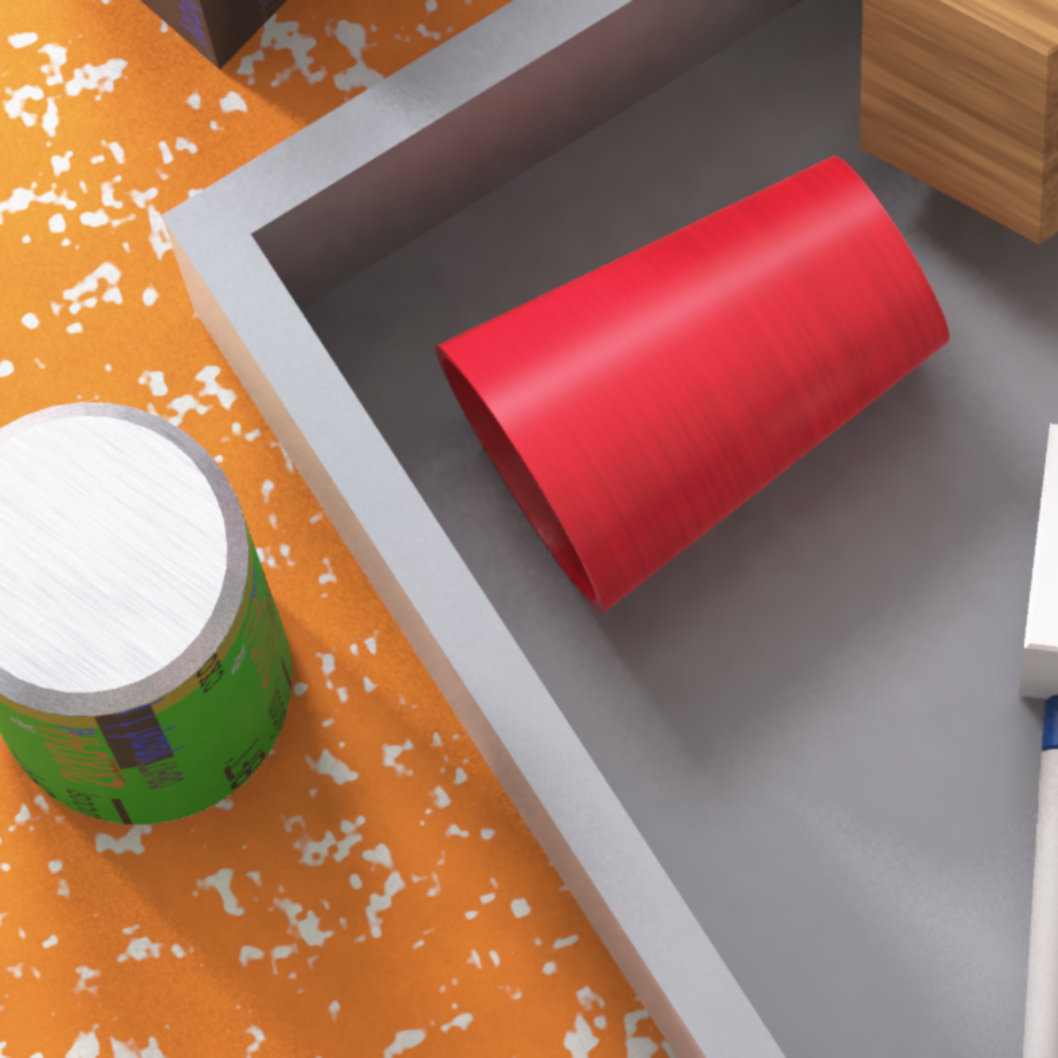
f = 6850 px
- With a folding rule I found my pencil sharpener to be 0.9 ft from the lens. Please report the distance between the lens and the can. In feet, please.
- 4.6 ft
